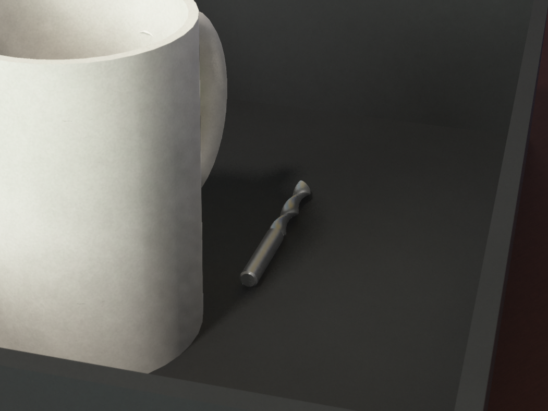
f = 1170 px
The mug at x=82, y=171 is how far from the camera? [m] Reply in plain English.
0.322 m from the camera.
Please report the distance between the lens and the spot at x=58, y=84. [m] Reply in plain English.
0.308 m from the camera.
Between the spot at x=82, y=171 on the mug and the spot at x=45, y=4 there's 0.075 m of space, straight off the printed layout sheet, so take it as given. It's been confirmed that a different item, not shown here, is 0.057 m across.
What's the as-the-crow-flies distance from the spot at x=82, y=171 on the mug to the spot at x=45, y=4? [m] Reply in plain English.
I get 0.075 m.
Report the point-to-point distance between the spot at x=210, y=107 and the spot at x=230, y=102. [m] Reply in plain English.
I get 0.129 m.
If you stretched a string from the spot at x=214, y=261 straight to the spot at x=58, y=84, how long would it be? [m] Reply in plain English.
Straight line: 0.129 m.
